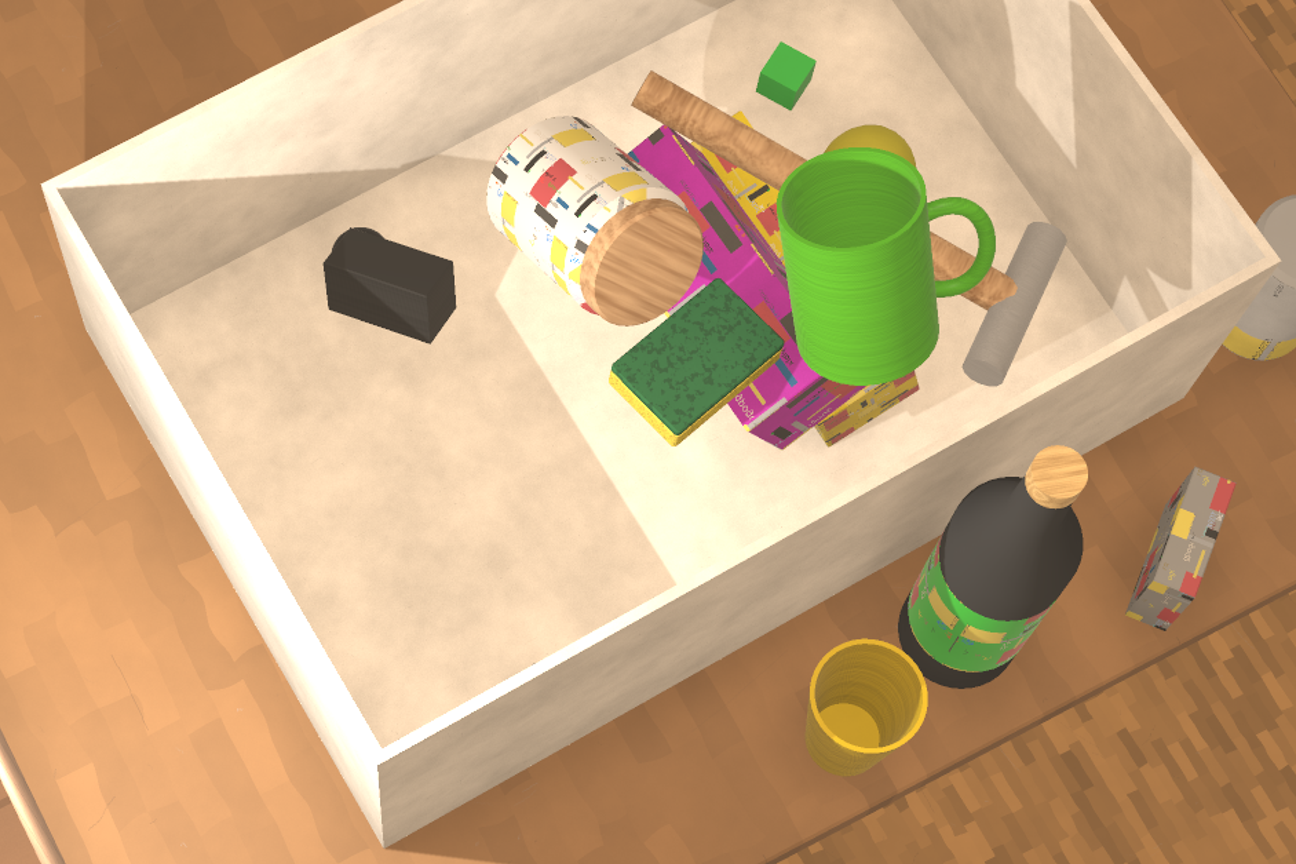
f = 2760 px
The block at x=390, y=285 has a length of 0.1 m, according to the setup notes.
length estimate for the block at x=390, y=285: 0.1 m
